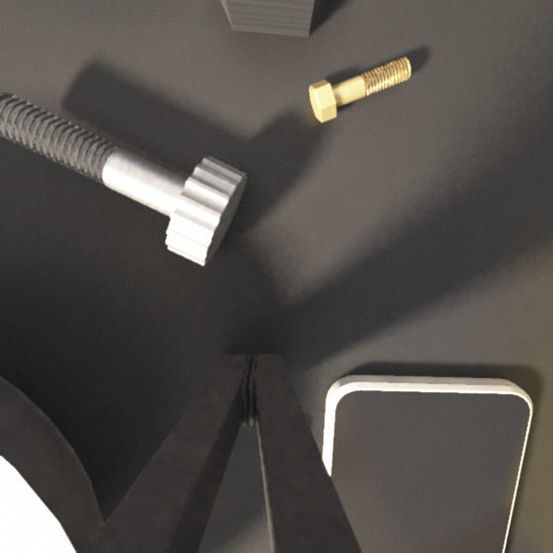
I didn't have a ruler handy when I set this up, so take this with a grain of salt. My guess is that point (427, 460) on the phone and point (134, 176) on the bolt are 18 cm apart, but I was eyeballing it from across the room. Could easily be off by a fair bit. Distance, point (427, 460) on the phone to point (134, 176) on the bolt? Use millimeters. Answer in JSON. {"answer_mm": 134}
